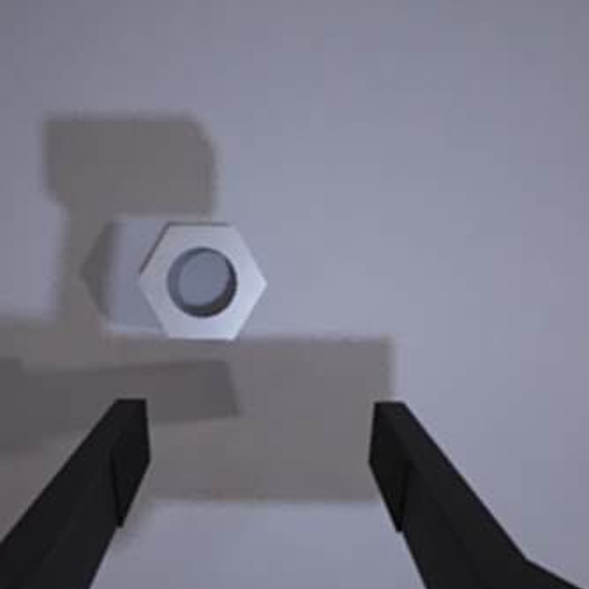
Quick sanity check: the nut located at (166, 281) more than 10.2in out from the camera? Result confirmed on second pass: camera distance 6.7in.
no

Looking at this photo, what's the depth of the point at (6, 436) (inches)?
The depth is 7.4in.

